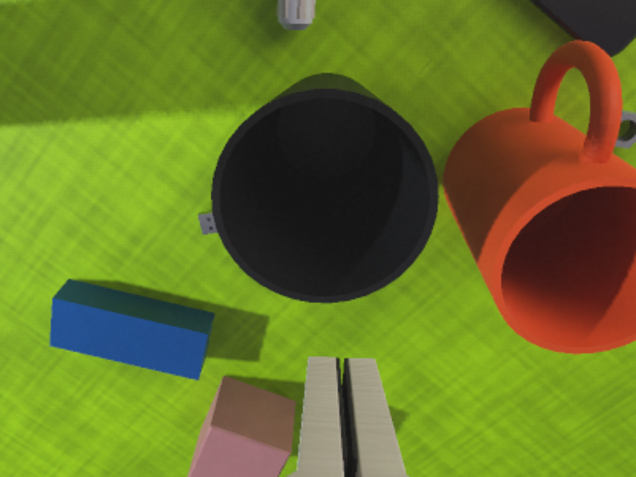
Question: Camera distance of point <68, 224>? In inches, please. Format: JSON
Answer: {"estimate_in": 13.5}

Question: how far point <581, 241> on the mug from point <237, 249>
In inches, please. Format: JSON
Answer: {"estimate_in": 6.7}

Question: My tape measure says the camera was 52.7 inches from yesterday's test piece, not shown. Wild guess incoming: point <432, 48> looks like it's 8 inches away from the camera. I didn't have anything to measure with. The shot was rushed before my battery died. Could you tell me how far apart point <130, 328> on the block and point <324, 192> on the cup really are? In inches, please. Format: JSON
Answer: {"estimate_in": 5.4}

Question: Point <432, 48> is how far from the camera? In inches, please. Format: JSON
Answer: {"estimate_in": 11.9}

